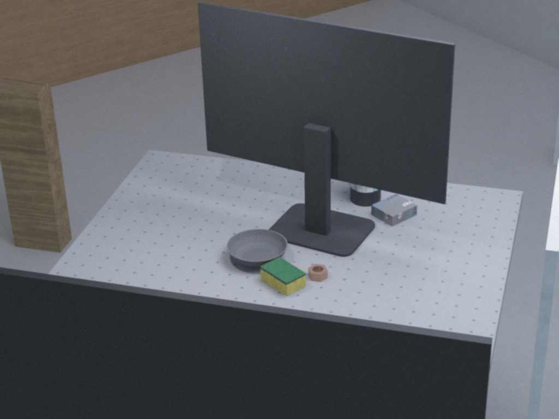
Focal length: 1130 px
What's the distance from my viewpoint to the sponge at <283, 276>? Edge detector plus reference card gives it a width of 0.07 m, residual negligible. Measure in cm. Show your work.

True span ≈ 7.0 cm (from the question)
Opposite edges: (275, 289), (290, 264)
Span in the image = √((290 - 275)² + (289 - 264)²) = 29 px
Distance = focal length · true span / span in the image = 1130 · 7.0 / 29 = 272.8 cm
